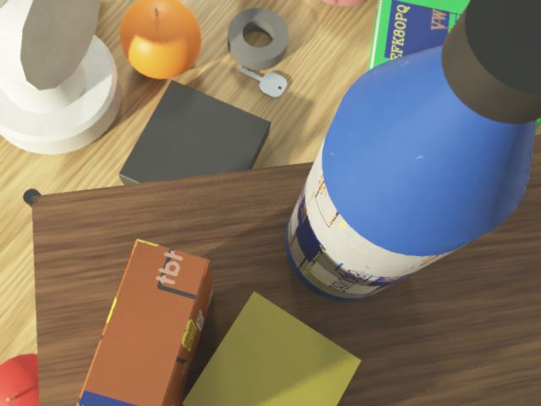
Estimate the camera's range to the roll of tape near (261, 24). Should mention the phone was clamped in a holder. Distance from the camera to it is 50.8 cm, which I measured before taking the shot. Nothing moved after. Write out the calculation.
Distance from the camera = 50.8 cm (given)
There's nothing to calculate: the depth is 50.8 cm.
